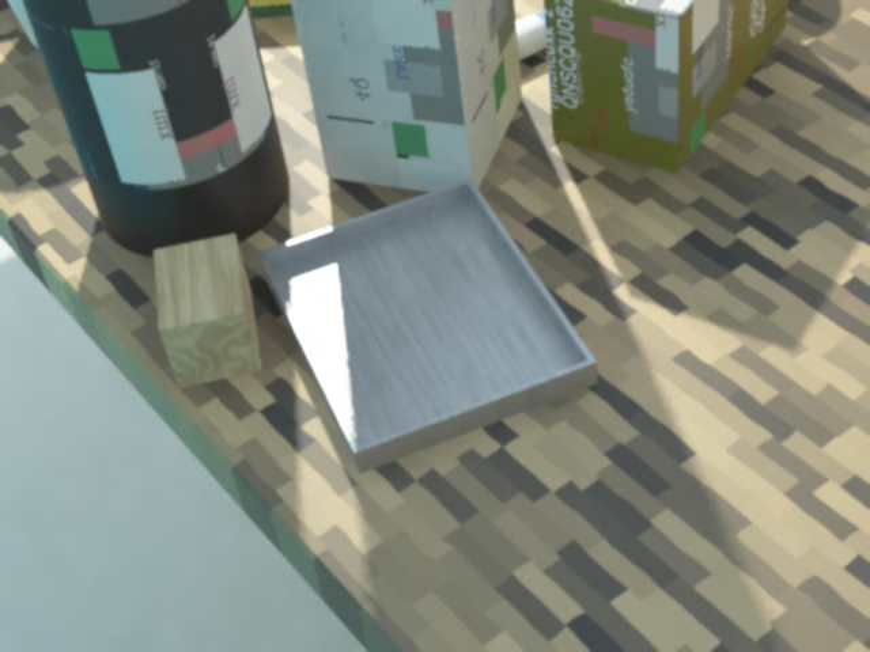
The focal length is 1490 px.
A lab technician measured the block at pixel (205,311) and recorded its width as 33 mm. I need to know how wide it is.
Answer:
33 mm.
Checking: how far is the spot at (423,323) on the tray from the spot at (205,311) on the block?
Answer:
Roughly 76 mm.
